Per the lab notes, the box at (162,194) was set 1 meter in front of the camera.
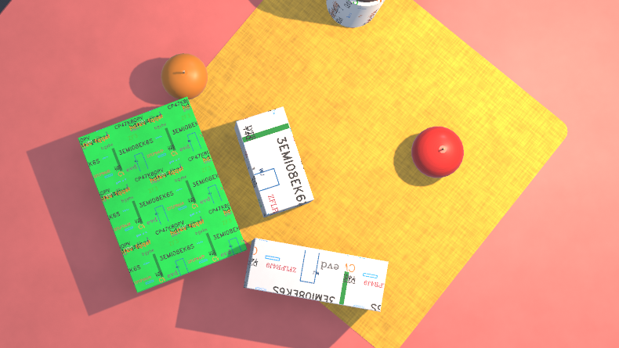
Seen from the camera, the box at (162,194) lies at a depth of 1 meter.
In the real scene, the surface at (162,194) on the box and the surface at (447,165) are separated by 0.27 meters, point to point.
